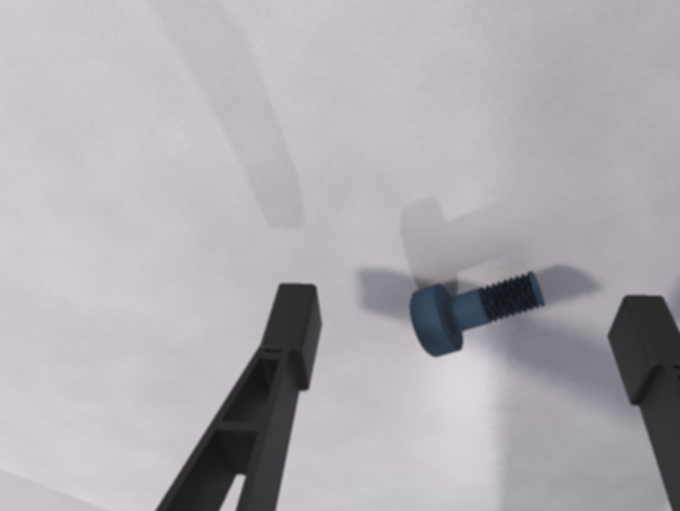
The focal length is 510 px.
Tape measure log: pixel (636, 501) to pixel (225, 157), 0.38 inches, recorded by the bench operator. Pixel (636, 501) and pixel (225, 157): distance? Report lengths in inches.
It looks closer to 9 inches, so I'd double-check that 0.38 inches.
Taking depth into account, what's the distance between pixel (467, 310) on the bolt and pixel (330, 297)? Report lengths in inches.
1.6 inches.
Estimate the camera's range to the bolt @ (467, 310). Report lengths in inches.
5.1 inches.
